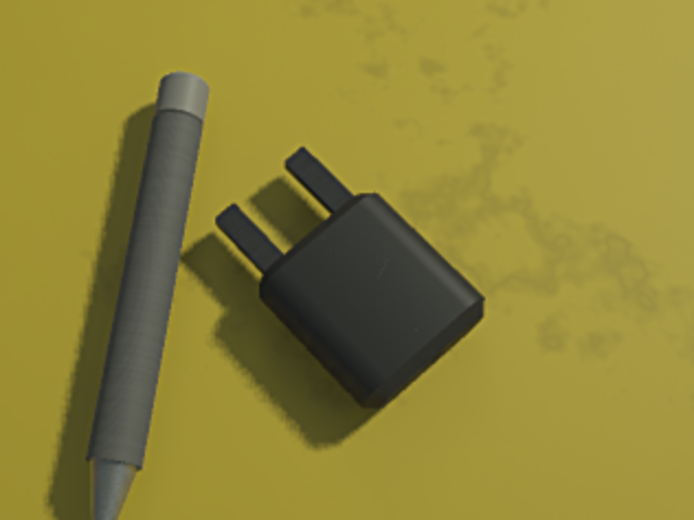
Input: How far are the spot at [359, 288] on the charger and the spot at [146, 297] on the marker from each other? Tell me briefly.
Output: approx 48 millimeters
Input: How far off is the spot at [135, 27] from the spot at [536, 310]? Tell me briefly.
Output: The distance is about 125 millimeters.
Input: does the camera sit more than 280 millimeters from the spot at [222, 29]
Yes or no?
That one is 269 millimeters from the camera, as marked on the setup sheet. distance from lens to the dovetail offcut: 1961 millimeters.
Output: No
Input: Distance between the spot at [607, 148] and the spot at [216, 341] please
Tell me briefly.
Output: Straight line: 97 millimeters.
